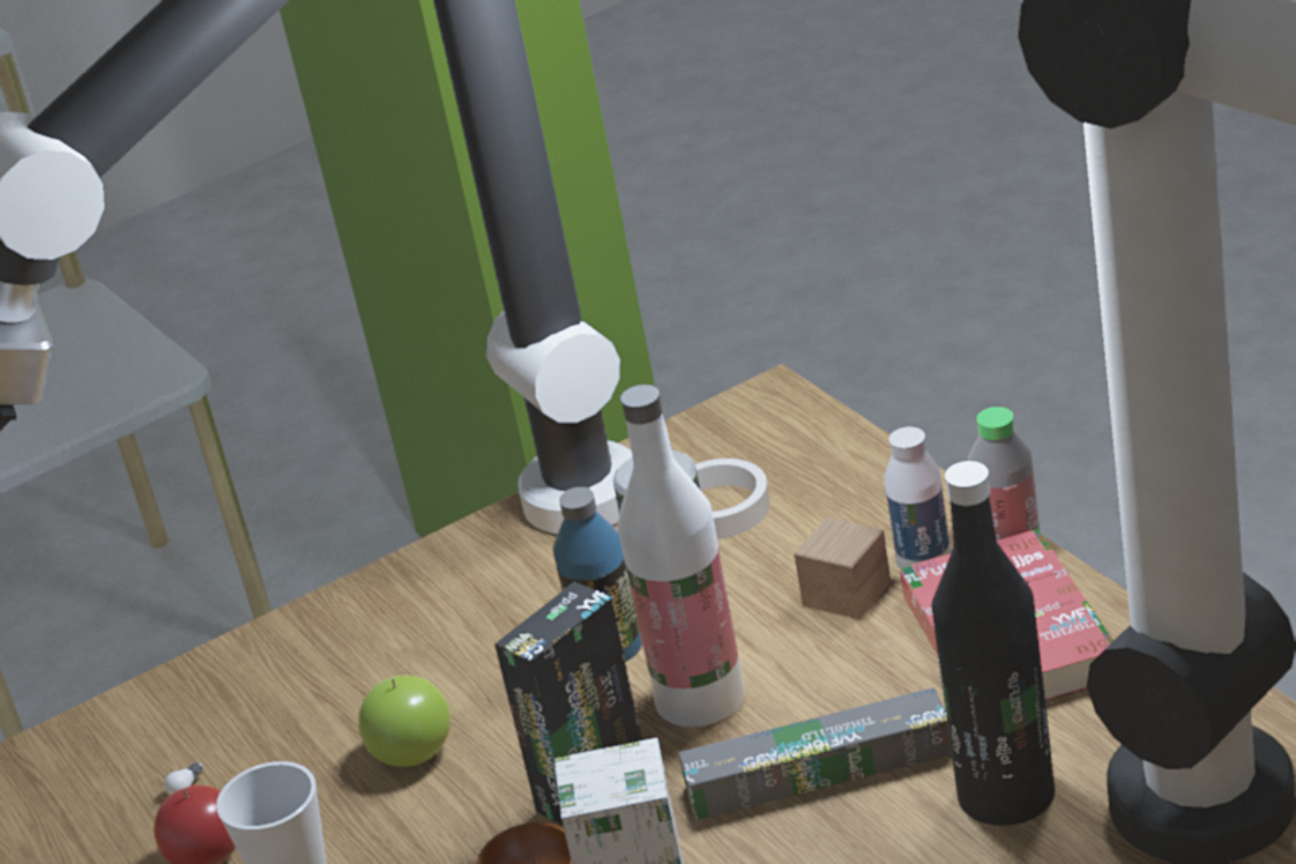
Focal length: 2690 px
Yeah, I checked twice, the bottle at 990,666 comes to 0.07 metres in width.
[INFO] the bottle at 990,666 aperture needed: 0.07 metres
